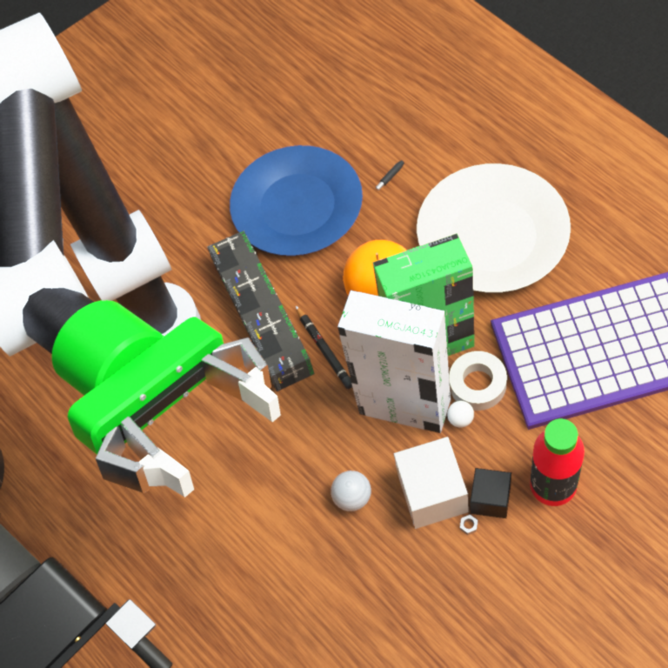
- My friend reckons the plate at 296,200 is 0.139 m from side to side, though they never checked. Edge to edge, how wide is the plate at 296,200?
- 0.153 m
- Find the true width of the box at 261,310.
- 0.045 m
